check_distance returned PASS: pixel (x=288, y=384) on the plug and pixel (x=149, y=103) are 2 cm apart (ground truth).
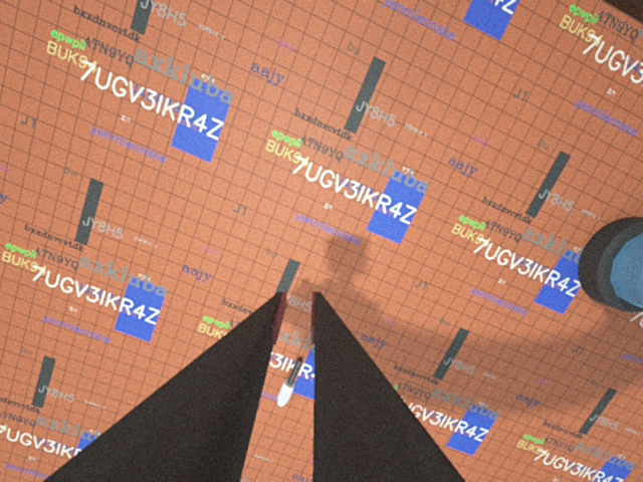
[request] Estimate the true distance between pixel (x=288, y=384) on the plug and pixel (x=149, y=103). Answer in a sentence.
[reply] I think there's been a mix-up: it looks like 28.5 cm, not 2 cm.
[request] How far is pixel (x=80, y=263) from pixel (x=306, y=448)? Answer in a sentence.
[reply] The distance is about 29.8 cm.
